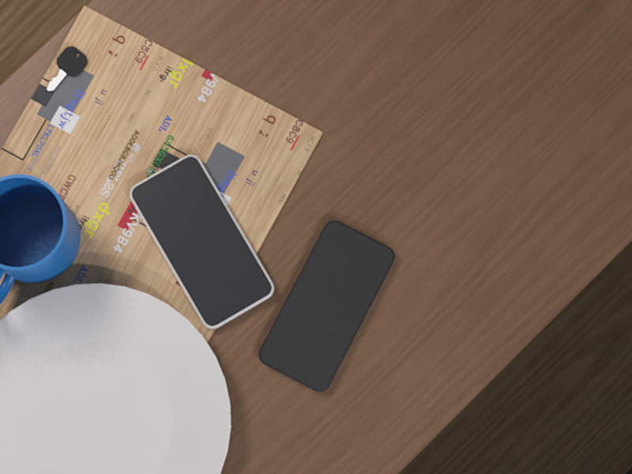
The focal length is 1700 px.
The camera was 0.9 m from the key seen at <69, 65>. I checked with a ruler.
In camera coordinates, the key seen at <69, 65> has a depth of 0.9 m.
